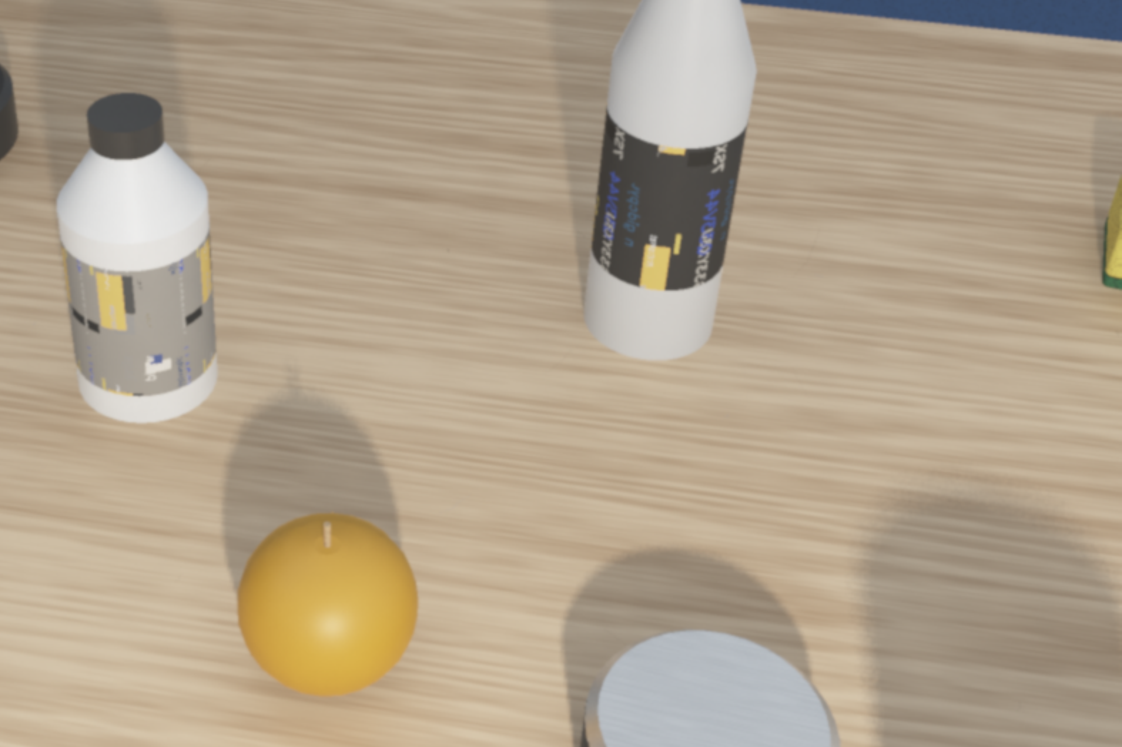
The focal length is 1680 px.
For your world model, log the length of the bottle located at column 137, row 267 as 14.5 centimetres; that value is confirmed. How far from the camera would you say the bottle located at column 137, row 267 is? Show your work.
Physical size = 14.5 cm, as given
Edges: (125, 92), (146, 421)
Size in pixels = sqrt((146 - 125)^2 + (421 - 92)^2) = 330 px
Depth = focal length * physical size / size in pixels = 1680 * 14.5 / 330 = 73.8 cm
